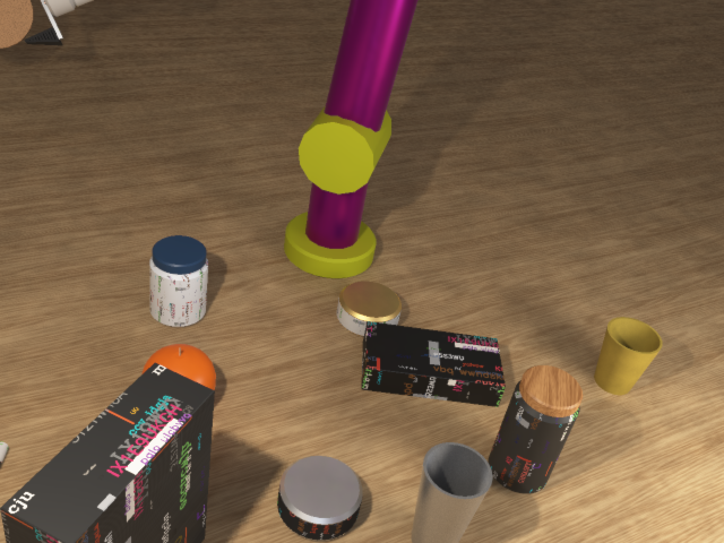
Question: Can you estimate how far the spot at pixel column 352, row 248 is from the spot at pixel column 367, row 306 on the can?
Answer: 5.1 in or so.

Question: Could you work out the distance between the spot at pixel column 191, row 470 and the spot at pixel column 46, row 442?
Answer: Around 9.8 in.

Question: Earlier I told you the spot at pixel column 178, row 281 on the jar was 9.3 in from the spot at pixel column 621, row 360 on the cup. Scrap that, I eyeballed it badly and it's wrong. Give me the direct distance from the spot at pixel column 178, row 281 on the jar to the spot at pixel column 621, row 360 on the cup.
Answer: ~22 in

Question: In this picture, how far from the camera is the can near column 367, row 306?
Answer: The camera is 41.2 in from the can near column 367, row 306.

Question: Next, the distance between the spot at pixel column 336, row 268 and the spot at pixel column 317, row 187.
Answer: Approximately 4.7 in.

